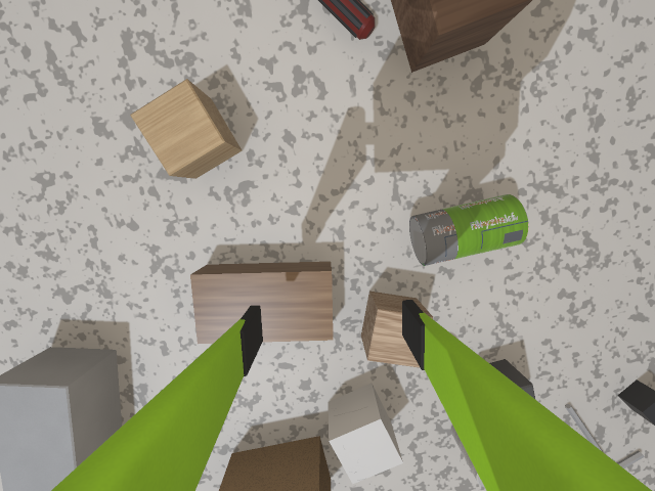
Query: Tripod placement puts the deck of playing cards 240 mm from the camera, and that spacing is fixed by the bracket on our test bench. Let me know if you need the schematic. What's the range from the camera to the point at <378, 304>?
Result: 189 mm
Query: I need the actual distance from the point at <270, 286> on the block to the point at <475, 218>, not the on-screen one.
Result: 129 mm
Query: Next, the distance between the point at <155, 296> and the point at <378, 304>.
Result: 157 mm
